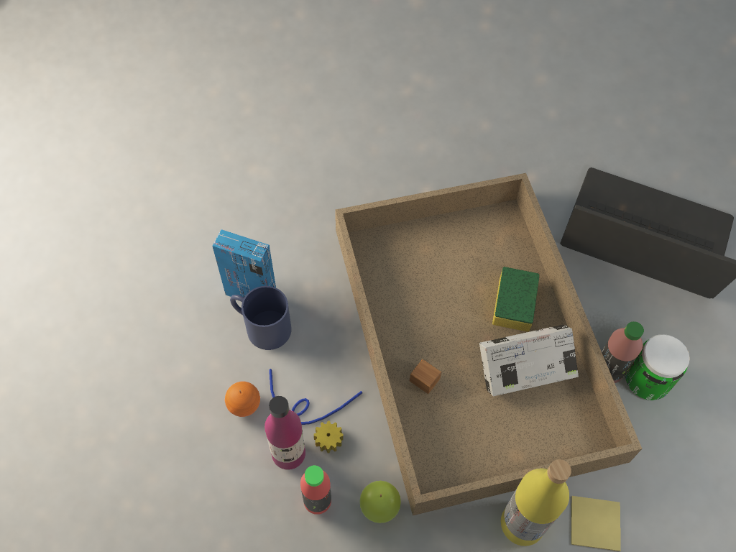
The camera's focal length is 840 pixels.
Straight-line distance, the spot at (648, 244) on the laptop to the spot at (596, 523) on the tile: 0.5 m.
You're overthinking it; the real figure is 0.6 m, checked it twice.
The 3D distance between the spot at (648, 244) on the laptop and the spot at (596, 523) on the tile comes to 0.6 m.
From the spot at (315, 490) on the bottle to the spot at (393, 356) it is 0.4 m.
